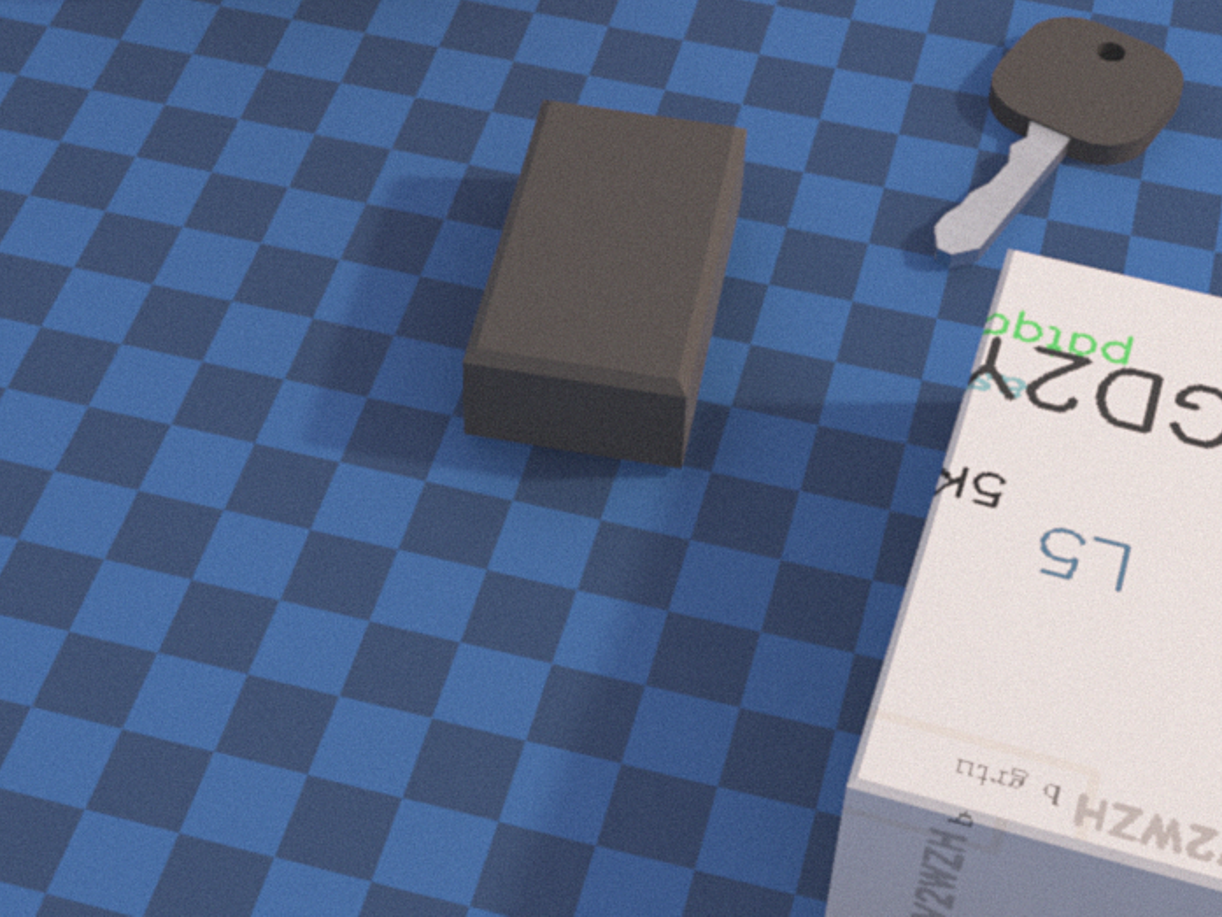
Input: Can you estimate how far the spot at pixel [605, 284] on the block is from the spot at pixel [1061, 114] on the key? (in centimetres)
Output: Taking depth into account, the spot at pixel [1061, 114] on the key and the spot at pixel [605, 284] on the block are 7.6 cm apart.
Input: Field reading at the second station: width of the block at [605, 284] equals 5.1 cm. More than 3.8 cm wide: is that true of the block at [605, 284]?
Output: yes
